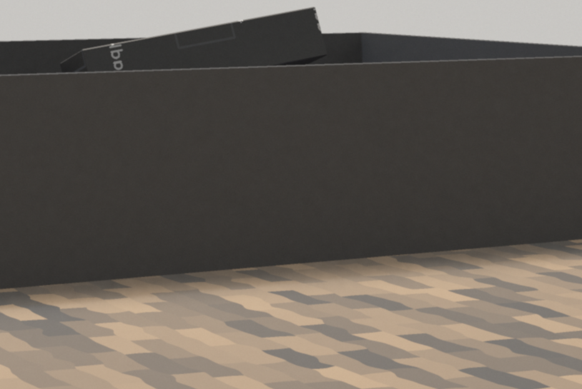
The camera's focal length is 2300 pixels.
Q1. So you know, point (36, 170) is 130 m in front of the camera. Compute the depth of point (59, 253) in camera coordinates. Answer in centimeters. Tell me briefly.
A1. Roughly 131.4 cm.

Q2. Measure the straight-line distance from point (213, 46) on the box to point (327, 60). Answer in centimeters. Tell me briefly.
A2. 23.5 cm

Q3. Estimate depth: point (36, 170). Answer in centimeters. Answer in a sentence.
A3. I think there's been a mix-up: it looks like 130.1 cm, not 130 m.

